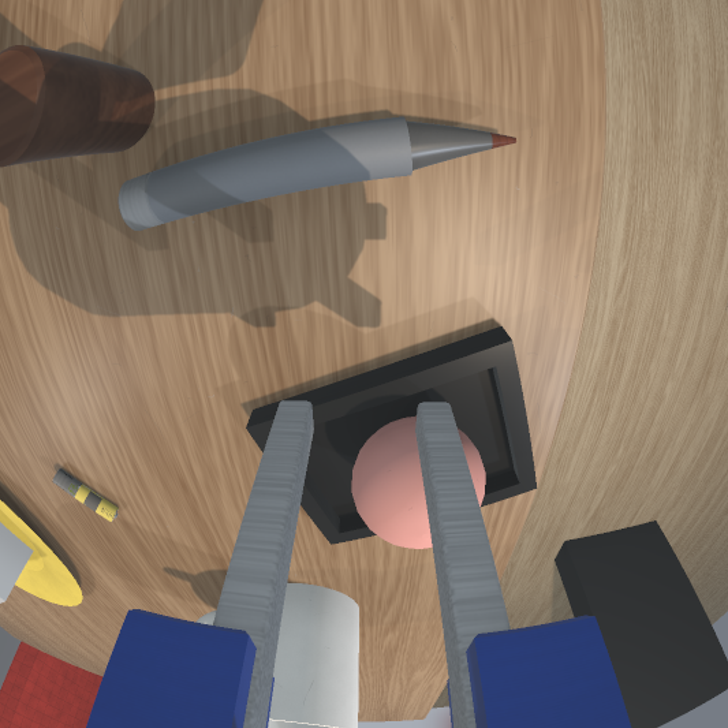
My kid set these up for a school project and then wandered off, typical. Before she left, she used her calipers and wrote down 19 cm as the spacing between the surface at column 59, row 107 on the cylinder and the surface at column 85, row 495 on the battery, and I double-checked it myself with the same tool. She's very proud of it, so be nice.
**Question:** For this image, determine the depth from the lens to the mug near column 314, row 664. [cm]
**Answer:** 17

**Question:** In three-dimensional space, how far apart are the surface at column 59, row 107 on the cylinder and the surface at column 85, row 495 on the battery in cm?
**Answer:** 19

